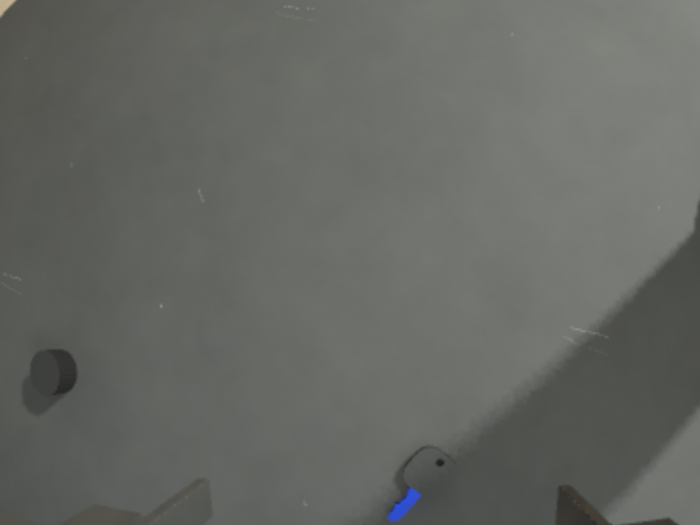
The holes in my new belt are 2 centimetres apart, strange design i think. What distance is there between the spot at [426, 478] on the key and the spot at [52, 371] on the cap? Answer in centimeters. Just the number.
20.7

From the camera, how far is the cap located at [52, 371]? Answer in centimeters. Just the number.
22

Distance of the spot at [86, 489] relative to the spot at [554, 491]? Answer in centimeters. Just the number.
26.1

